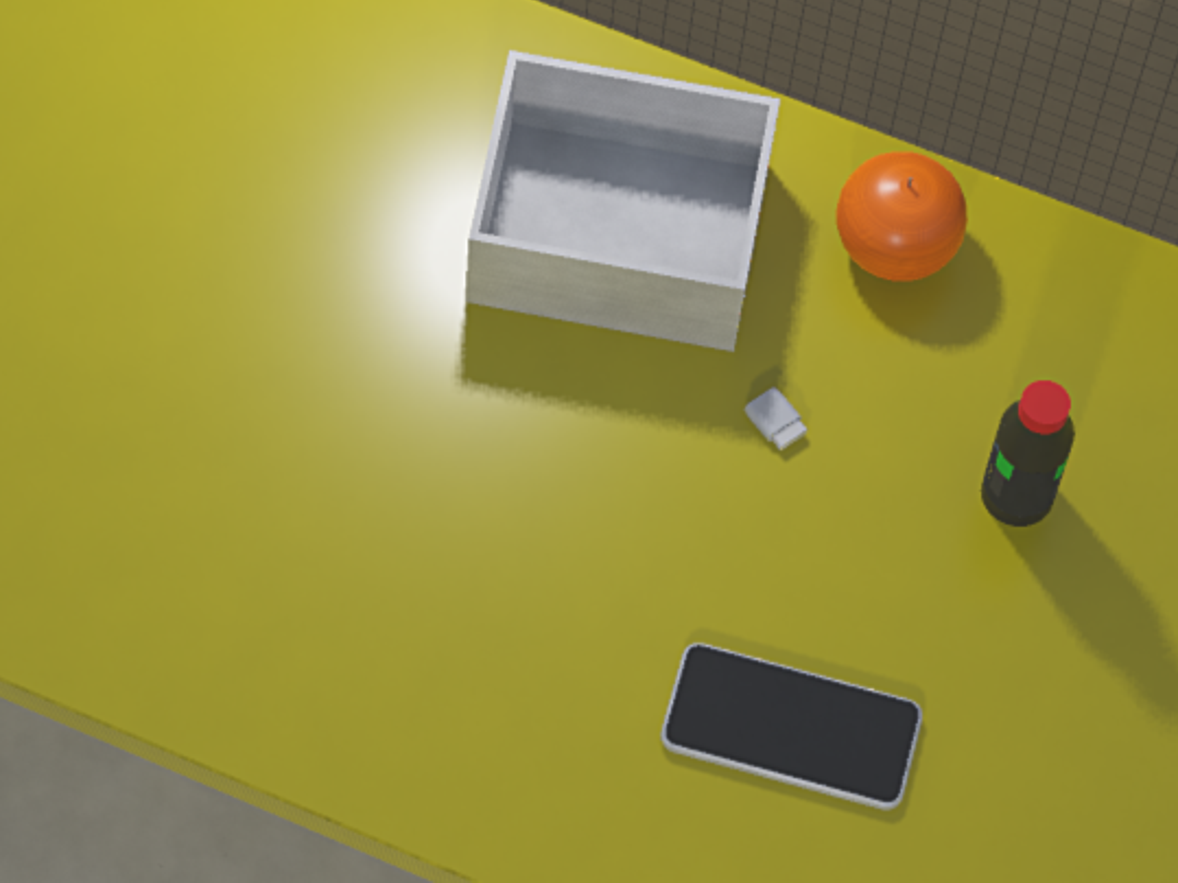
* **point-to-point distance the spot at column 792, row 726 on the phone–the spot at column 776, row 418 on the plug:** 0.21m
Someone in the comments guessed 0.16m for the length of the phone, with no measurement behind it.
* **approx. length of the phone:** 0.15m
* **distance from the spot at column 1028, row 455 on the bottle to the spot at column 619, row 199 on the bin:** 0.34m
